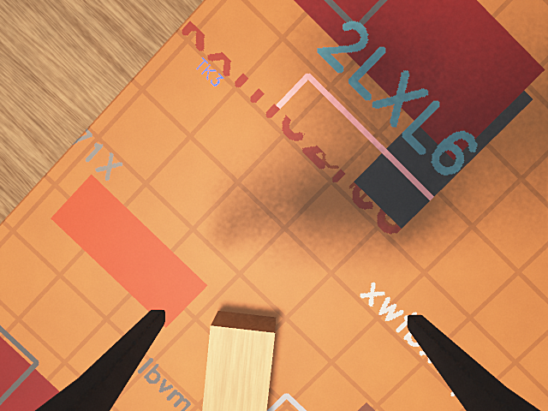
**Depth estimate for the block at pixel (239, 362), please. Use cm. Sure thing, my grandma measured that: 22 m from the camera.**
About 22 centimetres, going by the photo. Is 22 m a typo?

